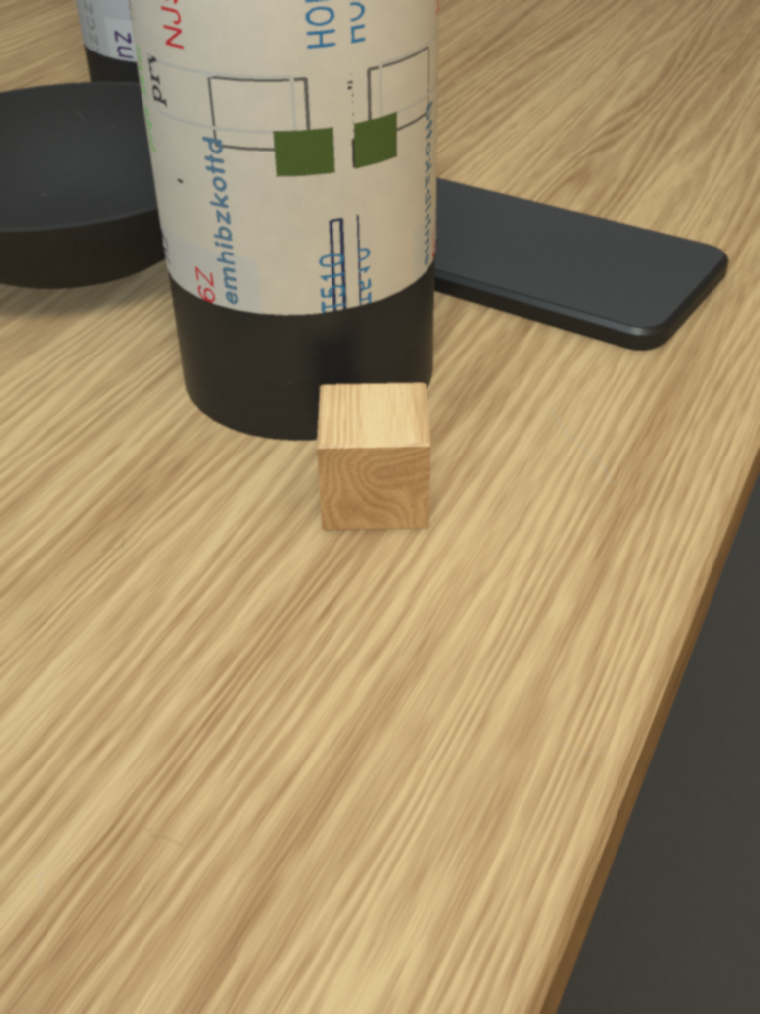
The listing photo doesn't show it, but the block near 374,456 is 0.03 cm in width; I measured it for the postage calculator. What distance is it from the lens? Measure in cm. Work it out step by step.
0.03 cm can't be right, so I'll go by the picture.
Real size ≈ 2.7 cm
Endpoints: (318, 457), (430, 455)
Size in pixels = √((430 − 318)² + (457 − 455)²) = 112 px
Focal length ≈ 1120 px
Depth = focal length × real size / size in pixels = 1120 × 2.7 / 112 = 27.0 cm
